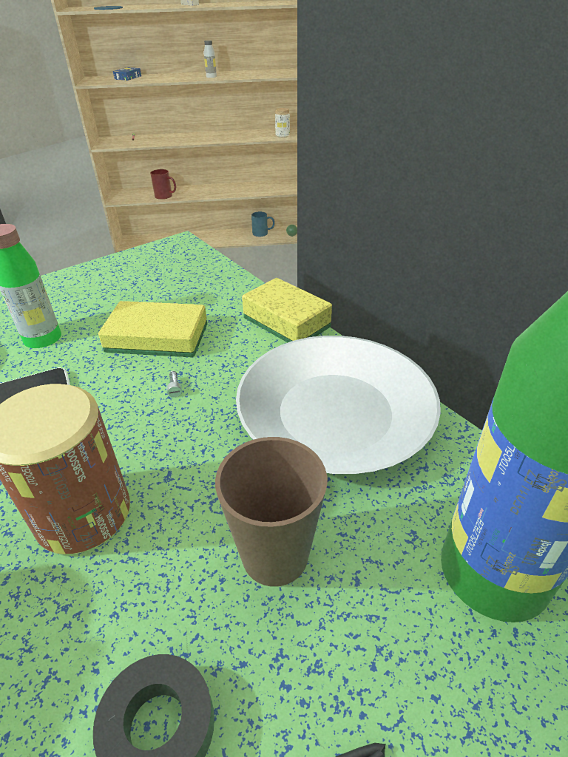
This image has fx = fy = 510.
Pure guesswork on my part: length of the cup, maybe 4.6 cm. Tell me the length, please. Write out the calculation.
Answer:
Depth: about 34.7 cm
Edge pixels: (248, 574), (282, 437)
Size in pixels = sqrt((282 - 248)^2 + (574 - 437)^2) = 141 px
Physical size = depth * size in pixels / focal length = 34.7 * 141 / 510 = 9.6 cm
